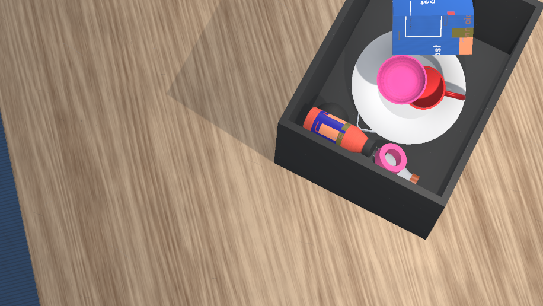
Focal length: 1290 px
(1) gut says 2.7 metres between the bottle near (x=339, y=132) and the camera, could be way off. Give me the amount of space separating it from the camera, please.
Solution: 2.14 metres
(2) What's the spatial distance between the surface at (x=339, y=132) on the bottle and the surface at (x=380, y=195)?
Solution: 0.13 metres
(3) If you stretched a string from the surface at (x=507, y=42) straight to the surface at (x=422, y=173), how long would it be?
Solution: 0.29 metres
